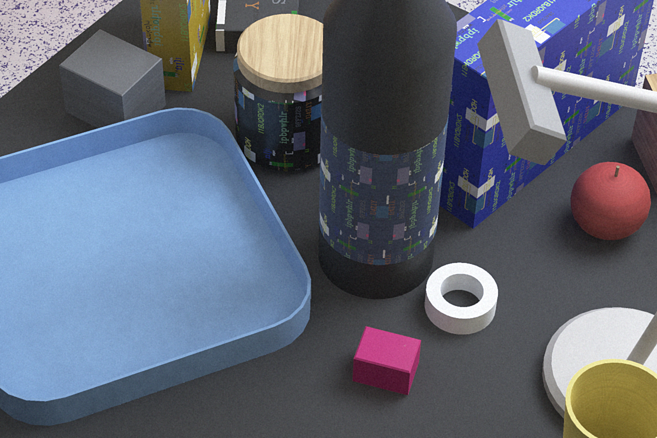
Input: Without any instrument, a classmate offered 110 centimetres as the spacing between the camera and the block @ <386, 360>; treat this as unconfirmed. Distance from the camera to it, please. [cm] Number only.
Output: 112.8
